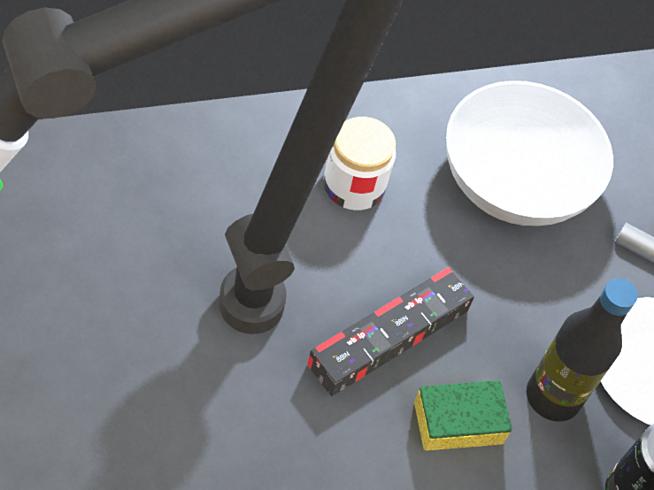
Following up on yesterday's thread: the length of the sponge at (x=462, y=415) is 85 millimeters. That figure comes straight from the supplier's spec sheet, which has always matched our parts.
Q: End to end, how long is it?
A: 85 millimeters
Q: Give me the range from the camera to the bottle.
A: 1106 millimeters
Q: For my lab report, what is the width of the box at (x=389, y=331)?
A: 47 millimeters
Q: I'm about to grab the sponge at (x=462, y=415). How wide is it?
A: 60 millimeters
